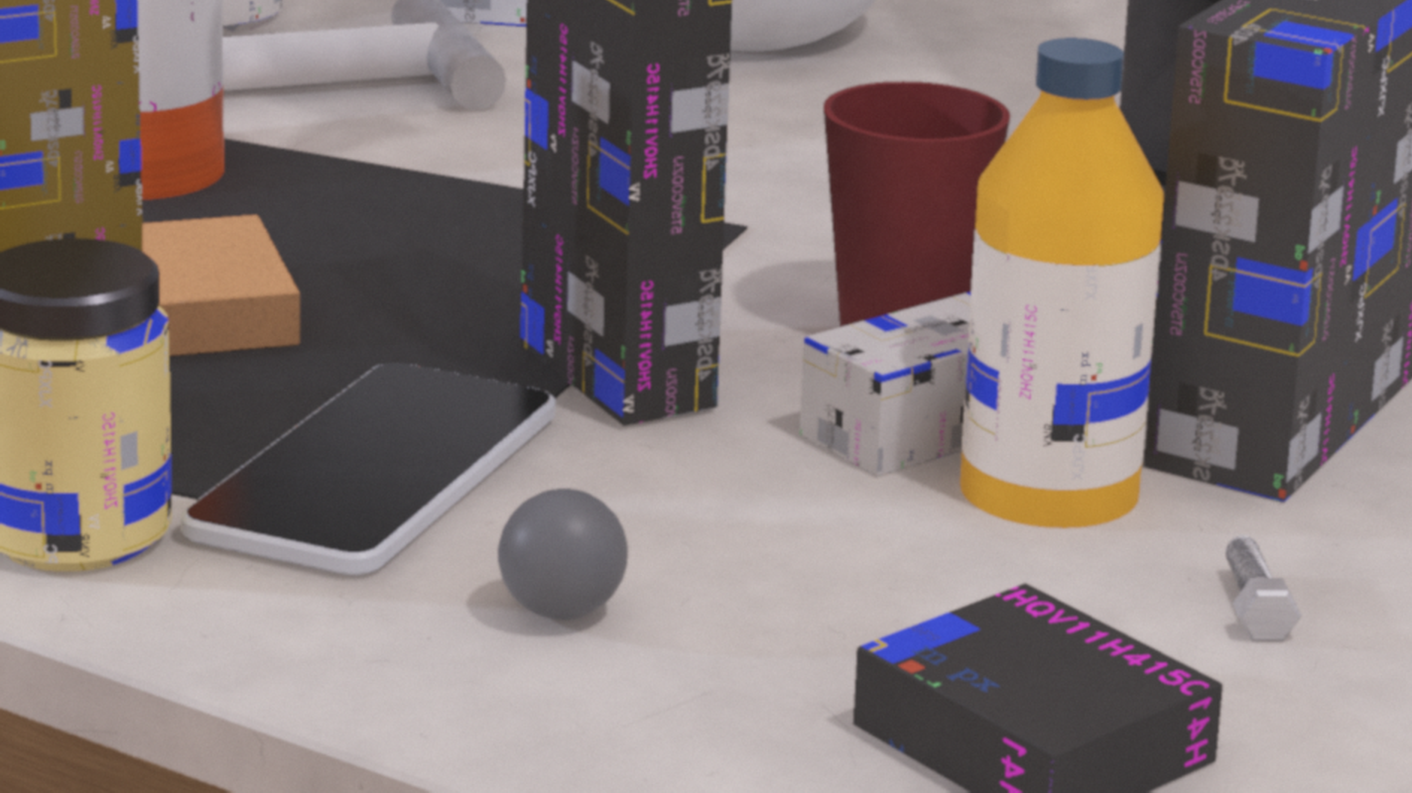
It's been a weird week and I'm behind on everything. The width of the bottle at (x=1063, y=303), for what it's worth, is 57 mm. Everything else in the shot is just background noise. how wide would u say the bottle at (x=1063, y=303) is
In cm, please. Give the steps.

True size ≈ 5.7 cm, as given
No estimate is needed, so the answer is 5.7 cm.
